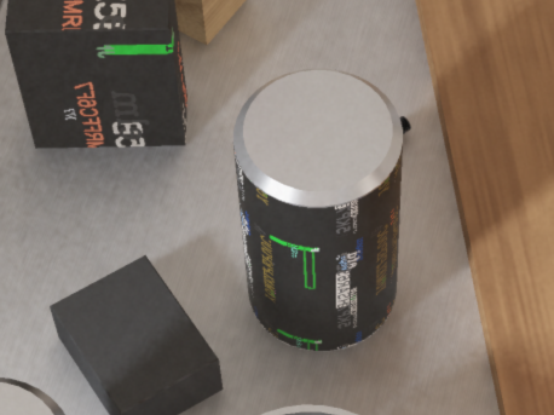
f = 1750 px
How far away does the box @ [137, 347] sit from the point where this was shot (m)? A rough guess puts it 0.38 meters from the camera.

~0.74 meters

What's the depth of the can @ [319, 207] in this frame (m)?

~0.67 meters

